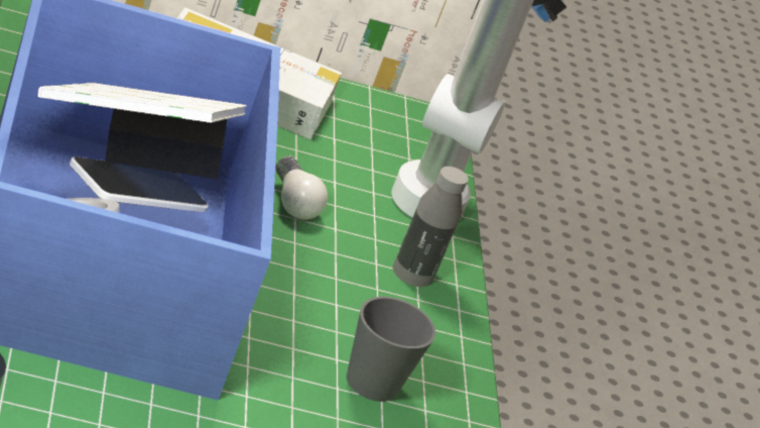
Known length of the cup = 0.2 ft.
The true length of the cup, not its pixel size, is 0.2 ft.
